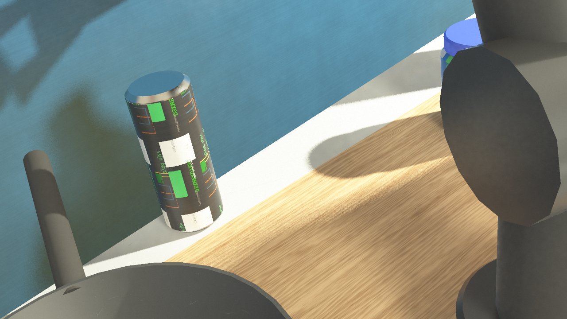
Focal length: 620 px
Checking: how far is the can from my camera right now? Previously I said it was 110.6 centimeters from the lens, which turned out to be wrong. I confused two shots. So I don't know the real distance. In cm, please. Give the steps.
Physical size ≈ 13.9 cm
Endpoints: (152, 73), (203, 229)
Size in the image = √((203 − 152)² + (229 − 73)²) = 164 px
Depth = focal length × physical size / size in the image = 620 × 13.9 / 164 = 52.5 cm
